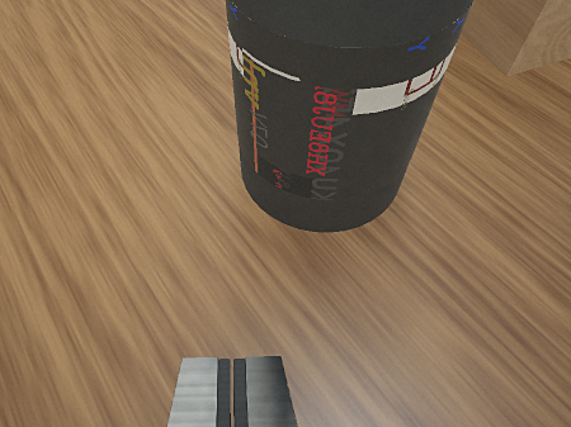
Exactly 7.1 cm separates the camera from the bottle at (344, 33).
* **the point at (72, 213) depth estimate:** 12.4 cm.
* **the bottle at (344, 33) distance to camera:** 7.1 cm.
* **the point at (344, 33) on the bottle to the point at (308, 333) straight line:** 6.8 cm.
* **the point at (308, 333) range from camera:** 10.9 cm.
